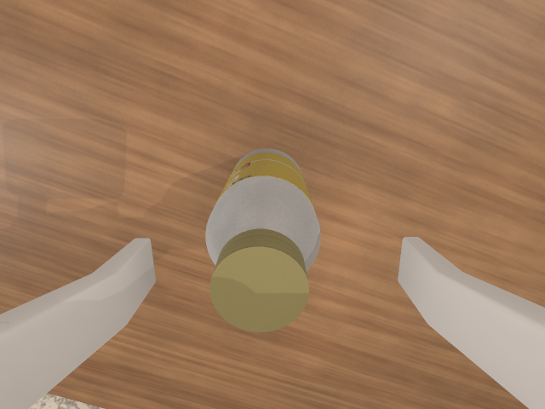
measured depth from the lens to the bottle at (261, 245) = 9.5cm
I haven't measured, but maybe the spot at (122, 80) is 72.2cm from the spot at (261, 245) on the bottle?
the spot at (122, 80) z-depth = 19.4cm
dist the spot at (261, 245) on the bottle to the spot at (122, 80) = 15.7cm
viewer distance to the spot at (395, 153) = 20.8cm
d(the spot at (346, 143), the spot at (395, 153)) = 3.2cm
